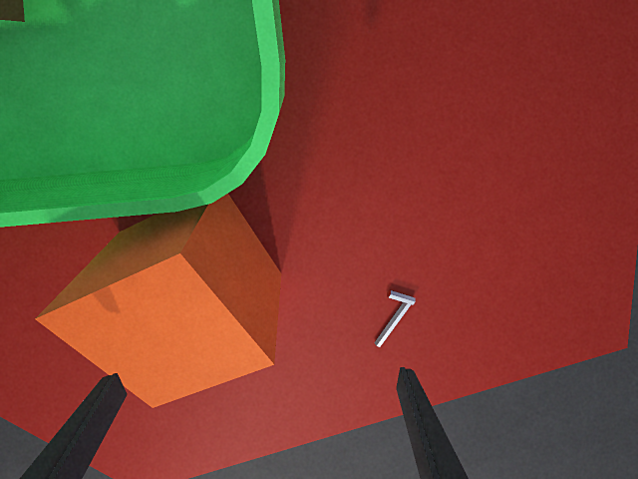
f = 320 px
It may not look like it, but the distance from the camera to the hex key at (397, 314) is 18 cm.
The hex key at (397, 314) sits 18 cm from the camera.
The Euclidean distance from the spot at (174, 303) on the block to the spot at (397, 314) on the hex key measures 12 cm.
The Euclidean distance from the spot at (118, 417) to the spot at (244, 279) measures 18 cm.
